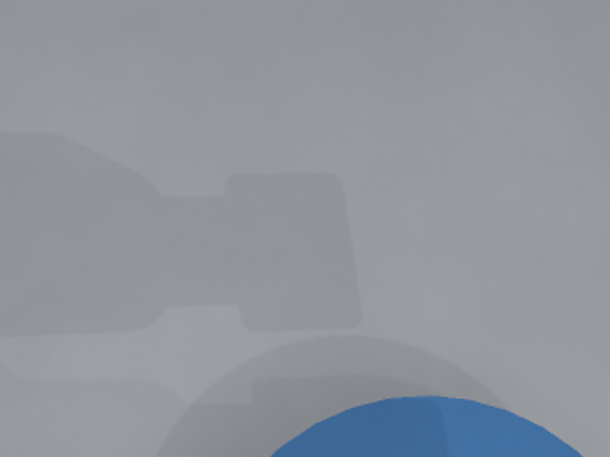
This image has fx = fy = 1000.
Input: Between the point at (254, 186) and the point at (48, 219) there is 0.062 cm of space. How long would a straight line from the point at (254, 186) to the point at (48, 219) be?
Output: About 0.062 m, going by the photo. Is 0.062 cm a typo?
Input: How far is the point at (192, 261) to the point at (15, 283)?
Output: around 0.05 m
